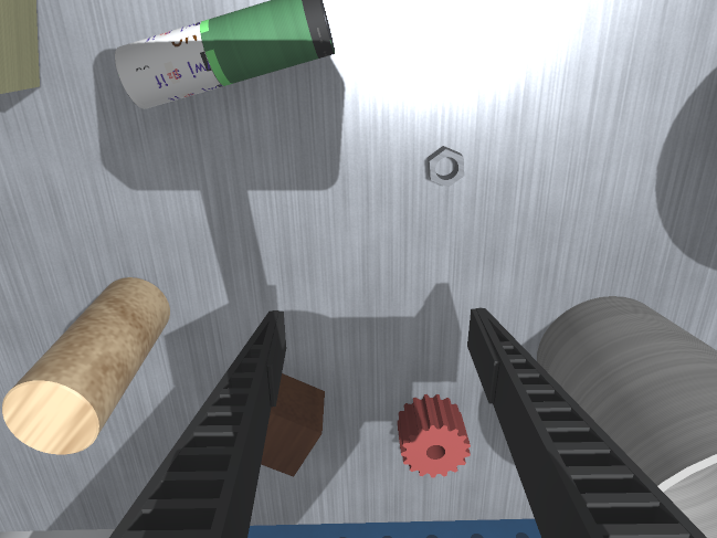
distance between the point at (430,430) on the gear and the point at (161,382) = 128 mm
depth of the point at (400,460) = 267 mm
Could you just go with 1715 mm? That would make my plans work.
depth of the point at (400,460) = 267 mm
